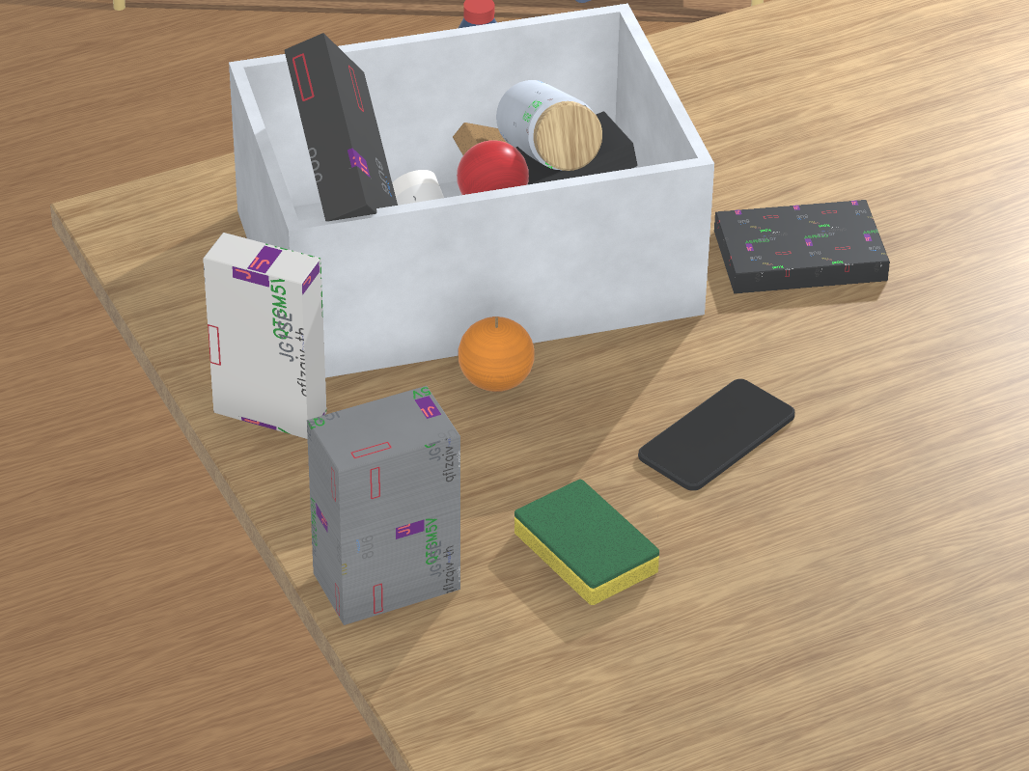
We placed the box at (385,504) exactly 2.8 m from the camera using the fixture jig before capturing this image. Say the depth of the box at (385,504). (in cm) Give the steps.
Depth = 280.0 cm (your figure)
No estimate is needed, so the answer is 280.0 cm.
